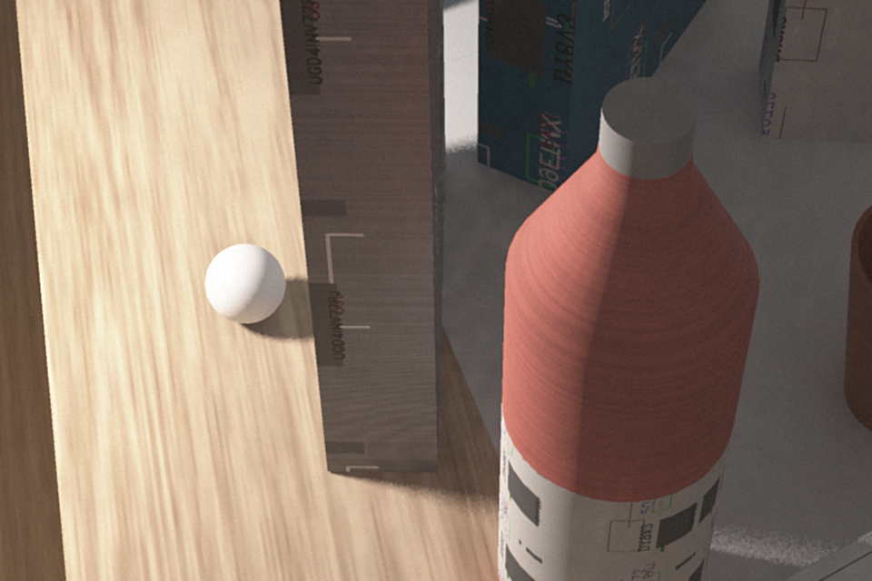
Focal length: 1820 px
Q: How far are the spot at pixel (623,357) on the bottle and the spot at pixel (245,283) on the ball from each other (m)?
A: ~0.329 meters
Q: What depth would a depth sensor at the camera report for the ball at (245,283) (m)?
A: The camera is 0.89 meters from the ball at (245,283).
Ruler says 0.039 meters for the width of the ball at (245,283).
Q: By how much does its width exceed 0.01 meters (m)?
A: That comes to 0.029 meters.
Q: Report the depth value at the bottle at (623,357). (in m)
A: 0.602 meters.
